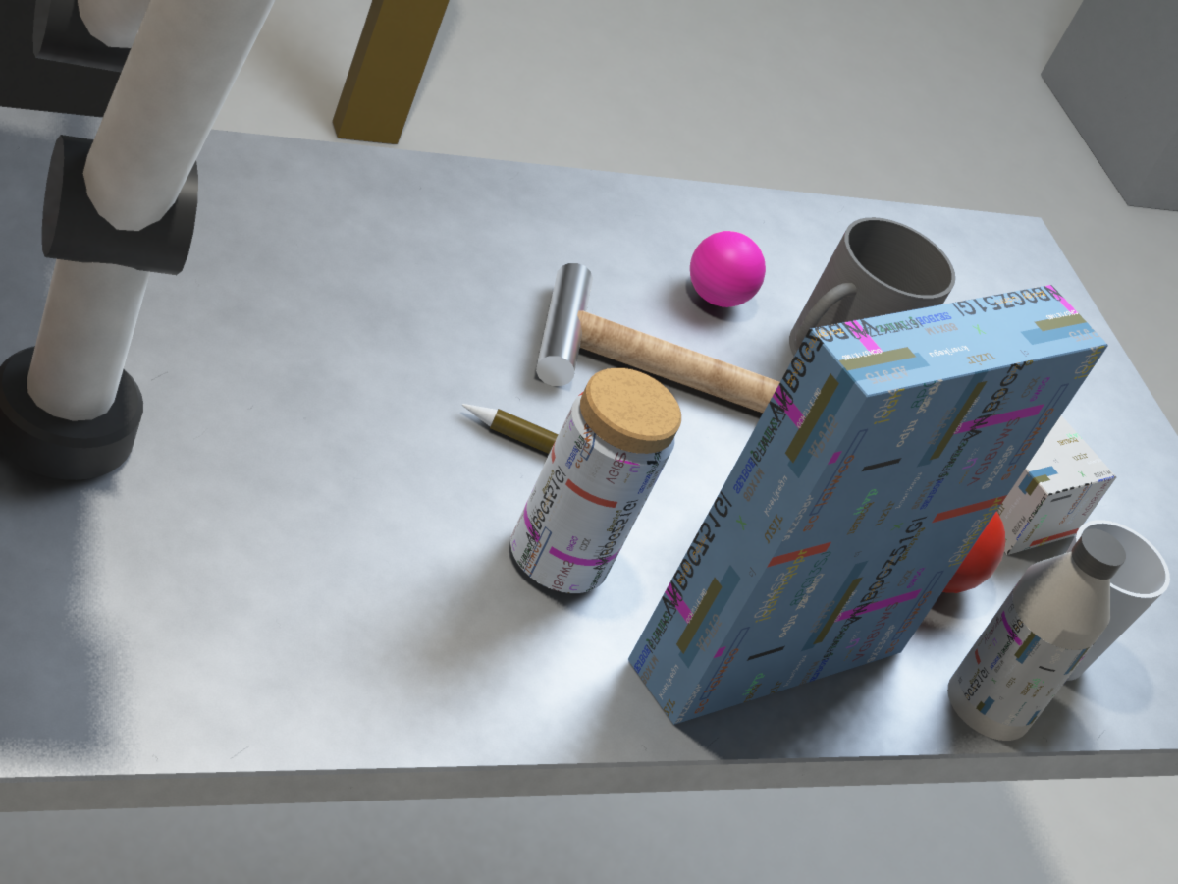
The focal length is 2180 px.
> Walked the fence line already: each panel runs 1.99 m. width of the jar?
around 0.06 m
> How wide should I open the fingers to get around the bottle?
around 0.06 m
